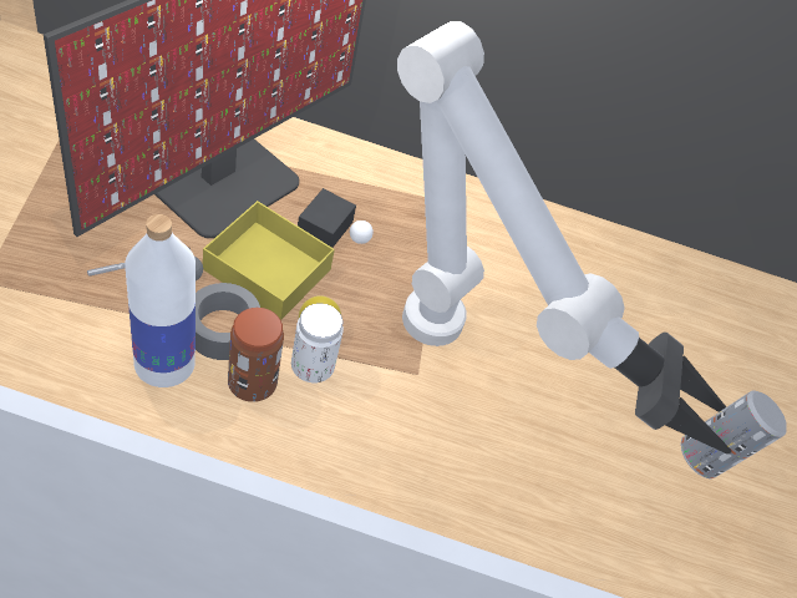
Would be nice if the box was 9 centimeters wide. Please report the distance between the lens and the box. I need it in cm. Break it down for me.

True size ~ 7.5 cm
Edge pixels: (309, 204), (347, 228)
Size in pixels = sqrt((347 - 309)**2 + (228 - 204)**2) = 45 px
Focal length ~ 920 px
Distance from the camera = focal length * true size / size in pixels = 920 * 7.5 / 45 = 153.3 cm
